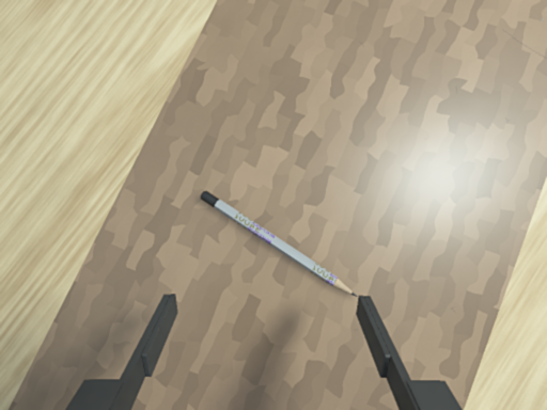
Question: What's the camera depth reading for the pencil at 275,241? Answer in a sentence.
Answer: The distance from the camera to the pencil at 275,241 is 19.5 cm.

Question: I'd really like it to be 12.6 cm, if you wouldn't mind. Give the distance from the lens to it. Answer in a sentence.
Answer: In camera coordinates, the pencil at 275,241 has a depth of 19.5 cm.

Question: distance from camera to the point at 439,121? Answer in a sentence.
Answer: Relative to the camera, the point at 439,121 sits at a depth of 20.7 cm.

